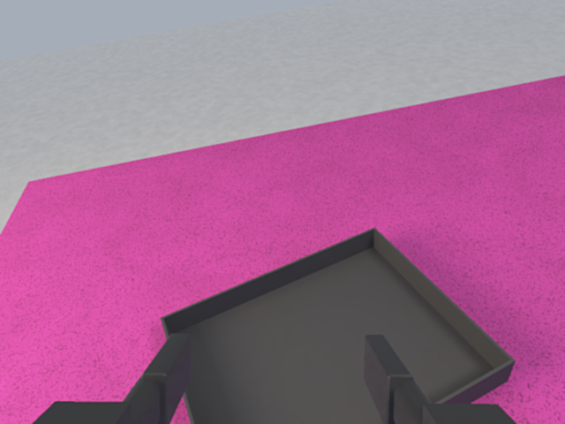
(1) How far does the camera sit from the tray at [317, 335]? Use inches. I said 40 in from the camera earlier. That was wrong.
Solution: 14
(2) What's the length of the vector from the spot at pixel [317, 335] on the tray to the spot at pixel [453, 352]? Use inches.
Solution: 4.2
